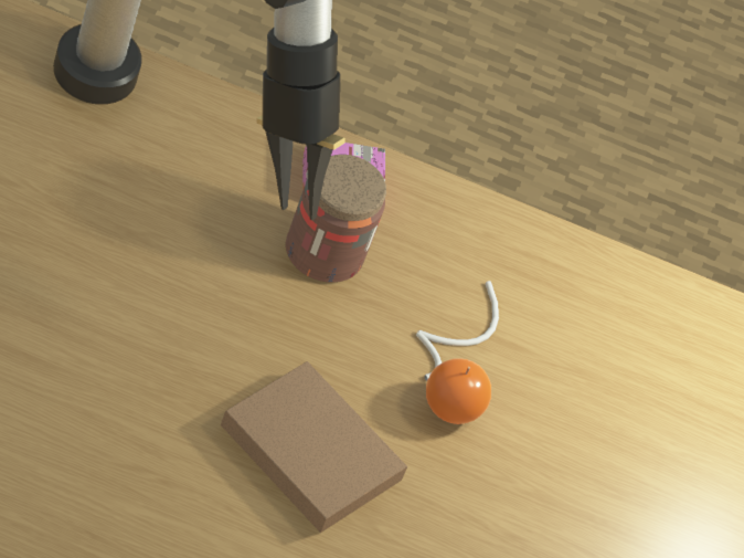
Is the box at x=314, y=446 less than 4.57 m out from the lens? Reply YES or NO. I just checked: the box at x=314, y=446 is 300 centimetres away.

YES

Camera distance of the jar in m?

around 3.09 m

